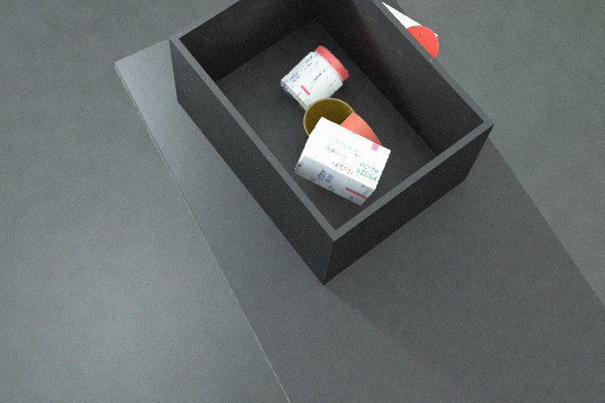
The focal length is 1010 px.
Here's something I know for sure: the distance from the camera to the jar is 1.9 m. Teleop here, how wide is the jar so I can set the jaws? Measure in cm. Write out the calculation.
Distance from the camera ≈ 190.0 cm (from the question)
Opposite edges: (292, 100), (336, 59)
Size in the image = √((336 - 292)² + (100 - 59)²) = 60 px
Physical size = distance from the camera · size in the image / focal length = 190.0 · 60 / 1010 = 11.3 cm
